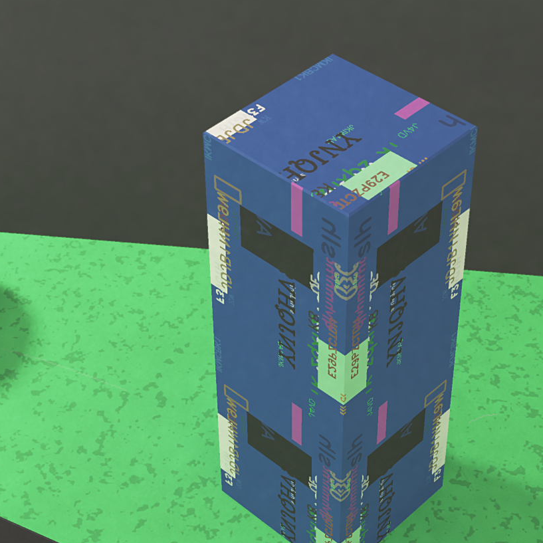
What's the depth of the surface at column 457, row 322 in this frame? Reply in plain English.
The surface at column 457, row 322 sits 61.3 cm from the camera.
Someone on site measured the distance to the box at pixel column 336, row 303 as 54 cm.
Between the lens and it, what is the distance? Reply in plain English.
The distance from the camera to the box at pixel column 336, row 303 is 54 cm.
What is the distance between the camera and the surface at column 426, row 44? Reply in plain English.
The camera sees the surface at column 426, row 44 at a depth of 95.7 cm.
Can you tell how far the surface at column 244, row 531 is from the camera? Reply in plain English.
The depth of the surface at column 244, row 531 is 66.5 cm.
